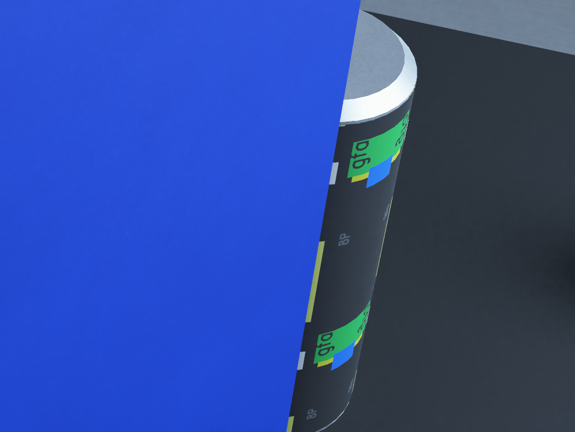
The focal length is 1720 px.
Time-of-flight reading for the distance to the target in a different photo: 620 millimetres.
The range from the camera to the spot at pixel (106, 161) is 332 millimetres.
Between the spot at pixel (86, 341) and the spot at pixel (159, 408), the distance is 48 millimetres.
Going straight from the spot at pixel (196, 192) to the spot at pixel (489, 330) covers 237 millimetres.
